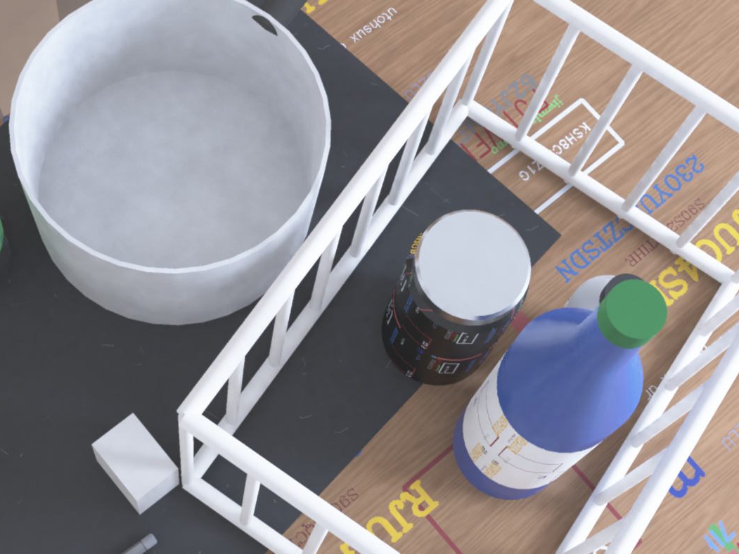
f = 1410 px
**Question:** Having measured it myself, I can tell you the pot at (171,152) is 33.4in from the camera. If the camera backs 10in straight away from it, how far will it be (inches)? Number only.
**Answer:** 43.4

